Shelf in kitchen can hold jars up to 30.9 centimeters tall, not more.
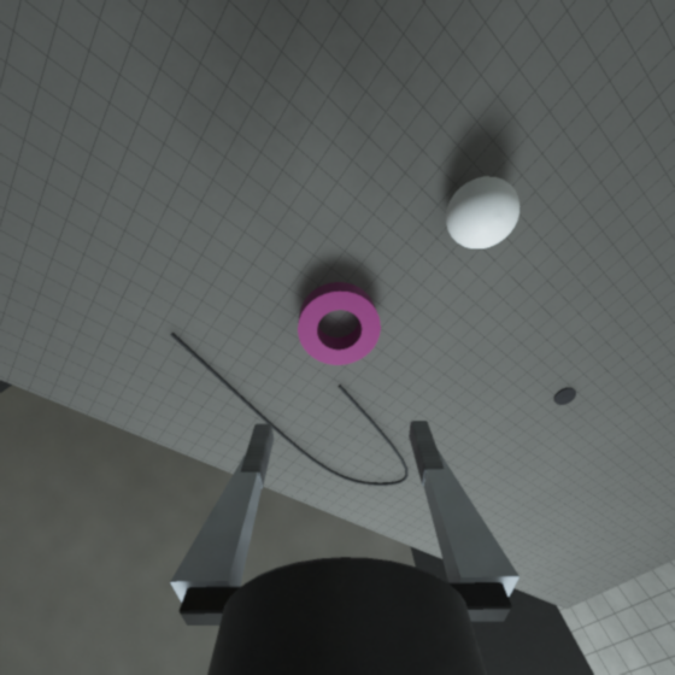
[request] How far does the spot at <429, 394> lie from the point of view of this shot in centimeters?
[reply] 27.7 centimeters.
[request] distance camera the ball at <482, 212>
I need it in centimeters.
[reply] 16.7 centimeters.
